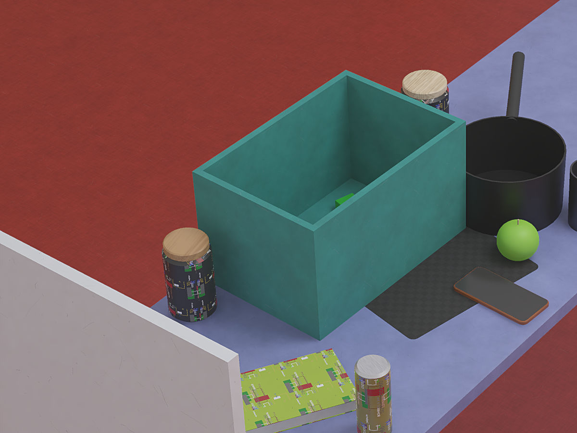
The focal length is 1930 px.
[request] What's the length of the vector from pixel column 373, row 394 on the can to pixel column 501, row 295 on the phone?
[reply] about 0.4 m
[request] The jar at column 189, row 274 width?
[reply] about 0.08 m
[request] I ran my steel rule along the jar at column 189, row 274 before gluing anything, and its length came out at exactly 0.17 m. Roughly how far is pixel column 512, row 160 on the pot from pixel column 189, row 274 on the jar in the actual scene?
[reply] about 0.75 m
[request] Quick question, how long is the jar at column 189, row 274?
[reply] 0.17 m
